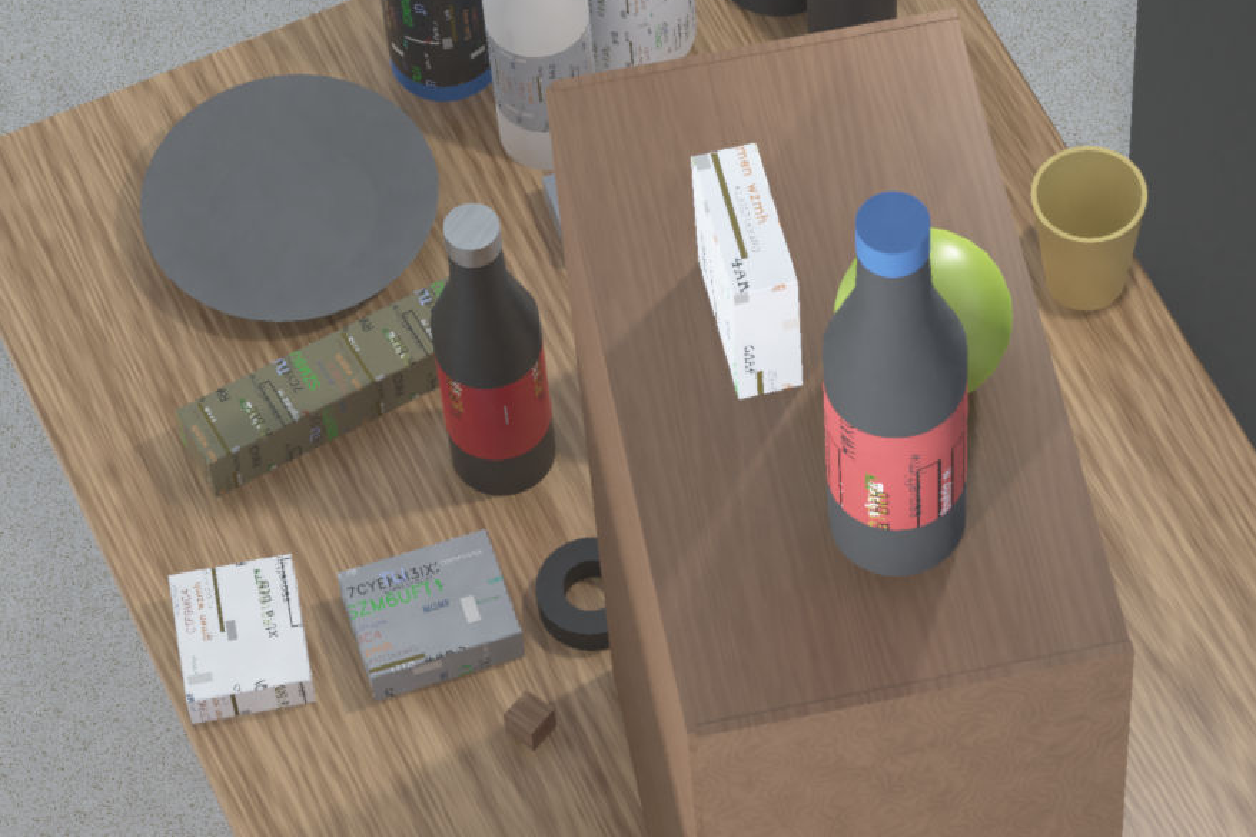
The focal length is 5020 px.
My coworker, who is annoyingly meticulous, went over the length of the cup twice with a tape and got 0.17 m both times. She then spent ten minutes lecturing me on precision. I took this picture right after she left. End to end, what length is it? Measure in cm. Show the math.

Actual size ≈ 17.0 cm (as stated)
Answer: 17.0 cm
